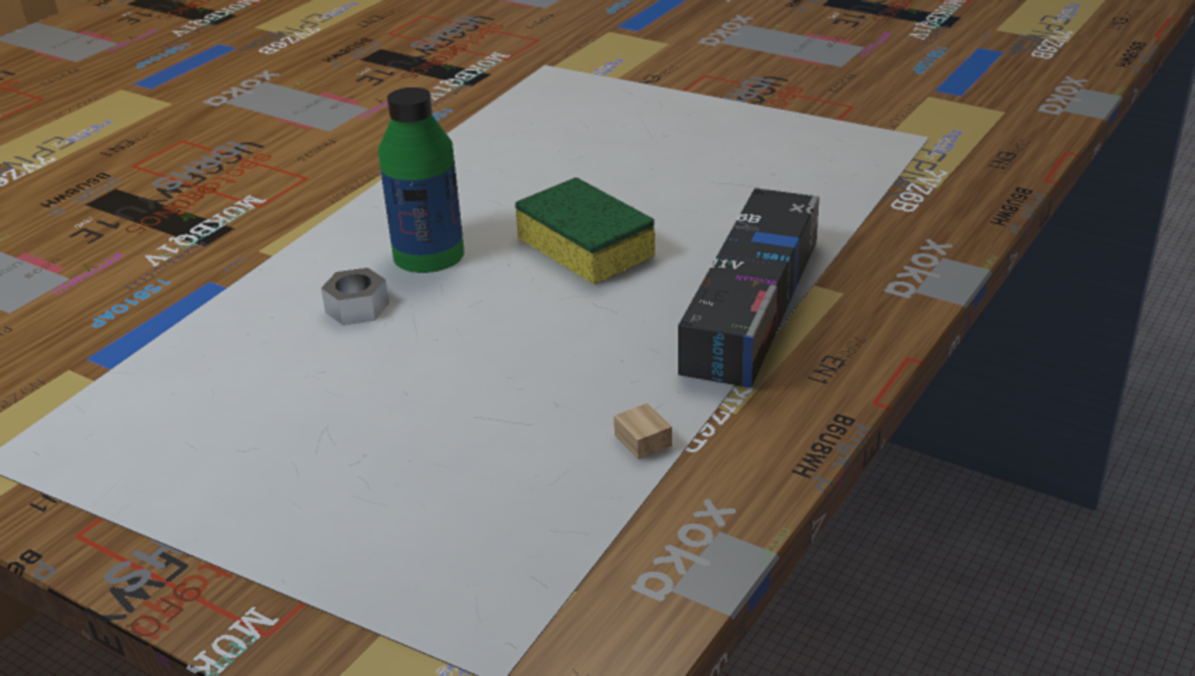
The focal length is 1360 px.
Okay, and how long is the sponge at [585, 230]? About 10.2 centimeters.
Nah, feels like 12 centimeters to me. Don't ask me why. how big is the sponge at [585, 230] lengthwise About 10.2 centimeters.
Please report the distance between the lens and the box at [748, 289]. About 87.1 centimeters.
